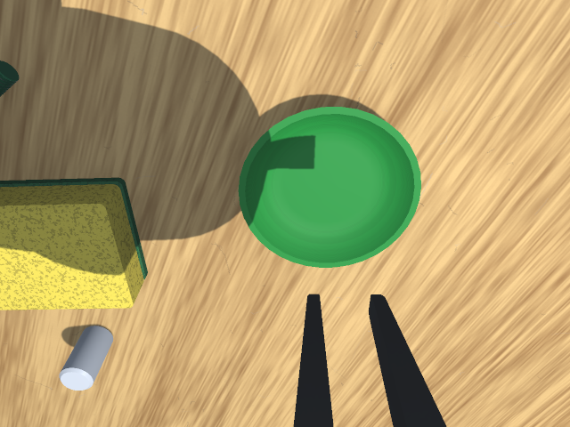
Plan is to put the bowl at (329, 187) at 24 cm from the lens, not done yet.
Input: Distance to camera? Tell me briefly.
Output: The depth of the bowl at (329, 187) is 20 cm.
